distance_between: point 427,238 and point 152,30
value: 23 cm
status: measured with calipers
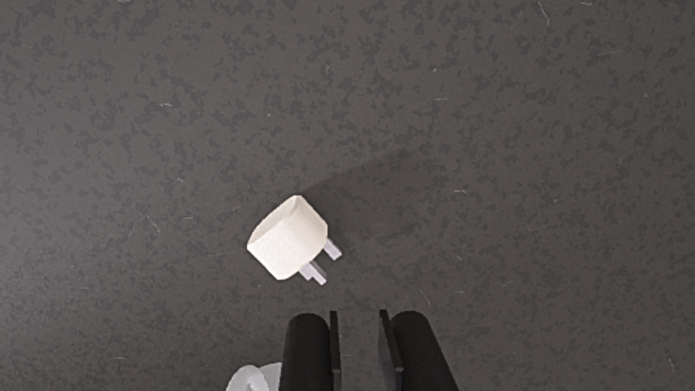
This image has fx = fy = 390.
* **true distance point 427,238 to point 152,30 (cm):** 23
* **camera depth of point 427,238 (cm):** 28.5
